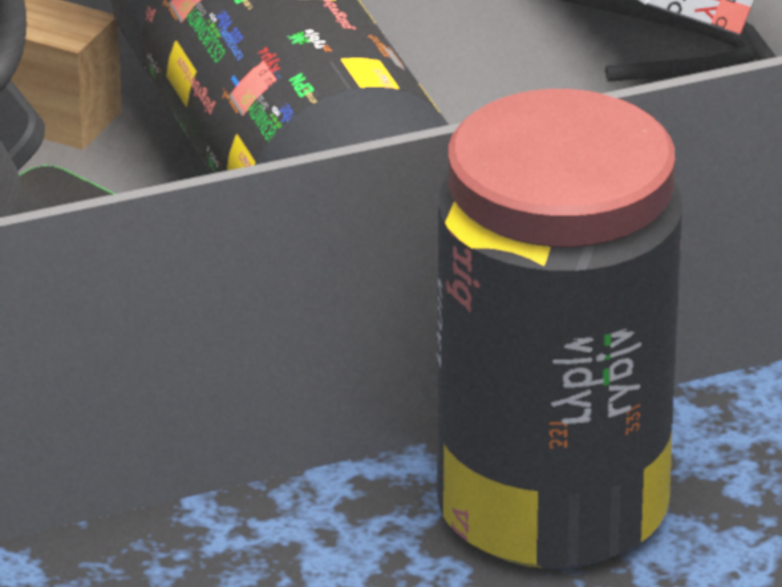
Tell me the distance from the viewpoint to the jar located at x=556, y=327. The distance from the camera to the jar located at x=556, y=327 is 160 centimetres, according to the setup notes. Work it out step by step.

Distance ≈ 160.0 cm (given)
No estimate is needed, so the answer is 160.0 cm.
